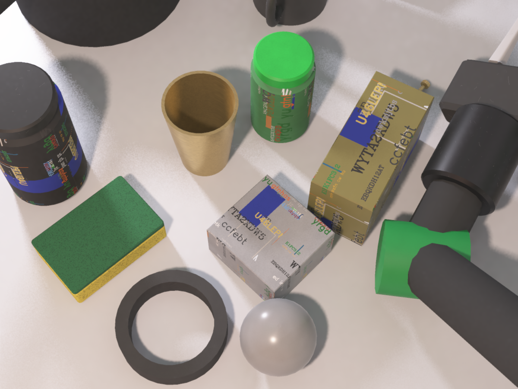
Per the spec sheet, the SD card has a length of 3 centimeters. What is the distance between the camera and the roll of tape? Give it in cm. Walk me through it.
Real span ≈ 9.8 cm
Edges: (116, 337), (227, 317)
Span in the image = sqrt((227 - 116)^2 + (337 - 317)^2) = 113 px
Focal length ≈ 820 px
Distance from the camera = focal length * real span / span in the image = 820 * 9.8 / 113 = 71.1 cm
